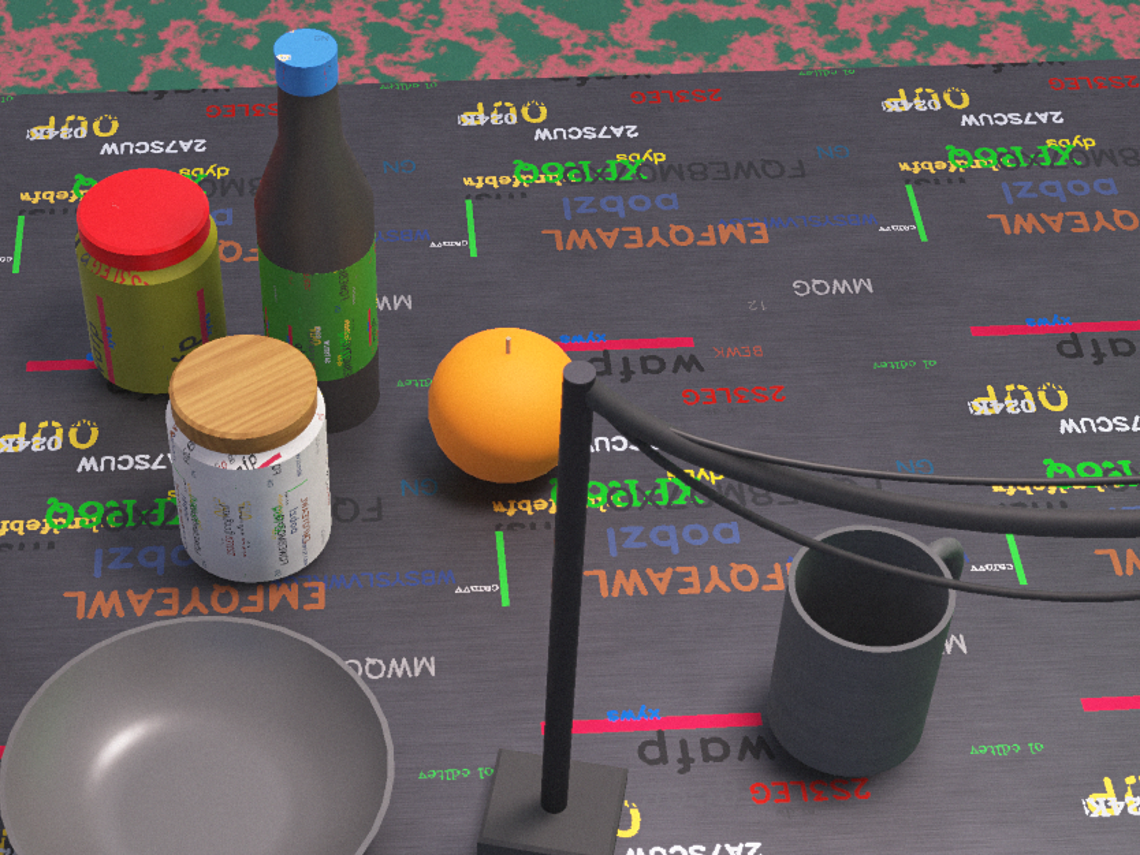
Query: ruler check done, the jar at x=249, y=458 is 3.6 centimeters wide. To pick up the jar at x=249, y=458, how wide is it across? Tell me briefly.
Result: 3.6 centimeters wide.
